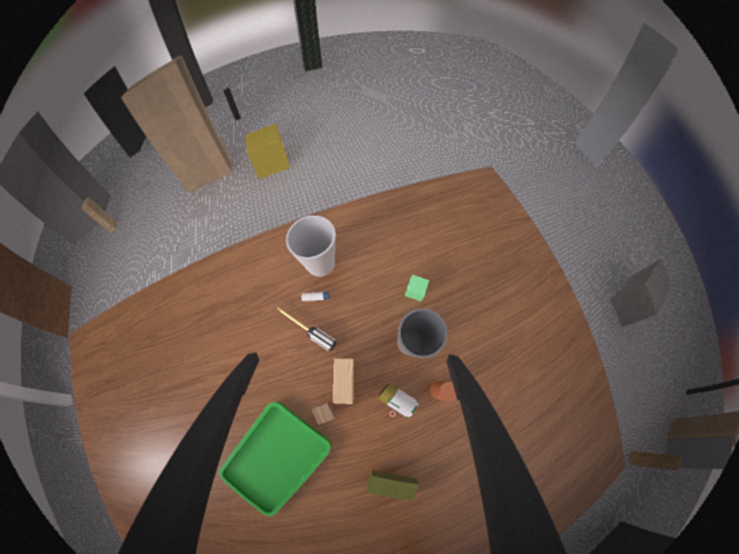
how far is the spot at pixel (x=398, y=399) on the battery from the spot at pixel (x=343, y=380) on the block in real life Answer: ~9.4 cm
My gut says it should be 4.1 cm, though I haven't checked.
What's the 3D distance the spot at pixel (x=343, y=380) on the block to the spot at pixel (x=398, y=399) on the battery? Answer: Straight line: 9.4 cm.
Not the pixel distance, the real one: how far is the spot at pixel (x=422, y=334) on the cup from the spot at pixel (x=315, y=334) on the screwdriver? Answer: Somewhere around 18.4 cm.
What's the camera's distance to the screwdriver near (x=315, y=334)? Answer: Estimated at 41.4 cm.
